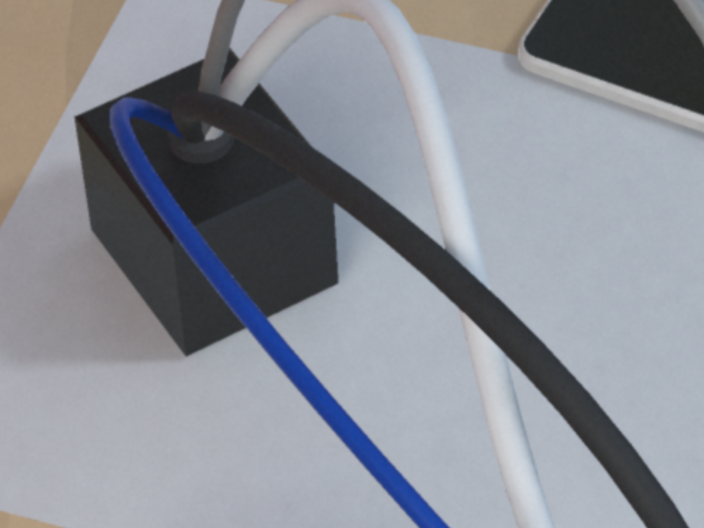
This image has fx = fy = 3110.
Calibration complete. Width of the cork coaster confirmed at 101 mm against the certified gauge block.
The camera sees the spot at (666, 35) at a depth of 1186 mm.
